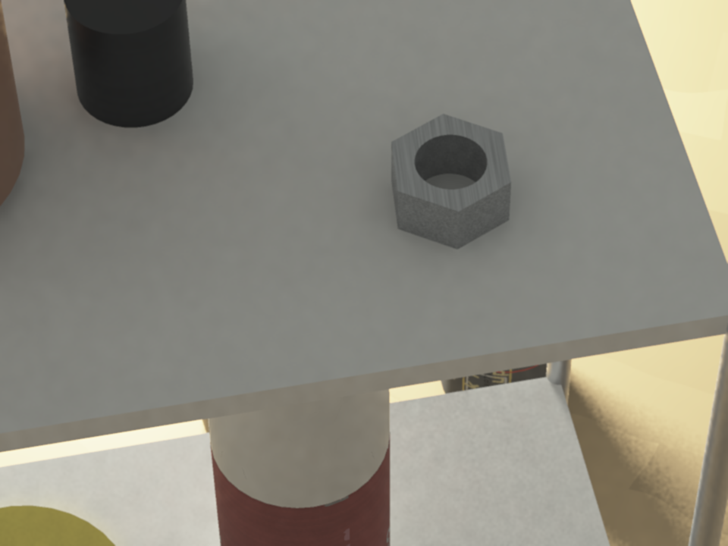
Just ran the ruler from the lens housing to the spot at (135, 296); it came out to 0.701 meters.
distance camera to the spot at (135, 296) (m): 0.701
